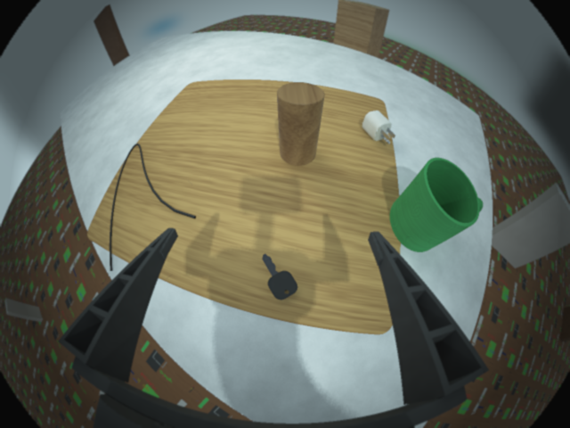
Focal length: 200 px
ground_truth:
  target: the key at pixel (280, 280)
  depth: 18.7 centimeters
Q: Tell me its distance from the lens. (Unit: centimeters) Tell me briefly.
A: 18.7 centimeters.
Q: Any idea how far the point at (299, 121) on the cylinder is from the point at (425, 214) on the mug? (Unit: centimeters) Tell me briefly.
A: Straight line: 14.8 centimeters.
